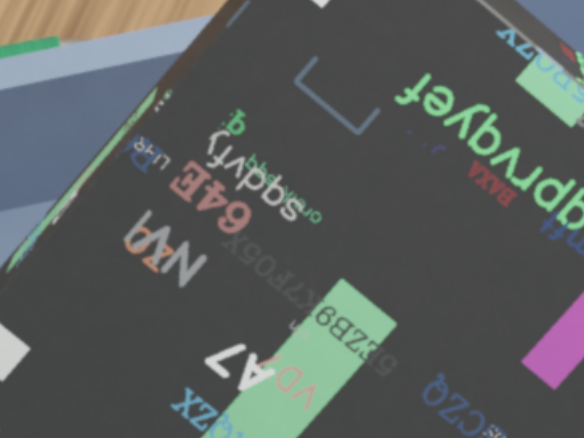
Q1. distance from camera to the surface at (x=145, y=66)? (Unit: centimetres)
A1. roughly 110.3 centimeters

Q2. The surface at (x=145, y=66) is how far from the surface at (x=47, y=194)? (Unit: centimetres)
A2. roughly 7.4 centimeters

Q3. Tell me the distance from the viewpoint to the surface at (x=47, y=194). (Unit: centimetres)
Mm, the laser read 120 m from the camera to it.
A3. That 120 m doesn't fit this picture. I'd estimate 115.3 centimeters.

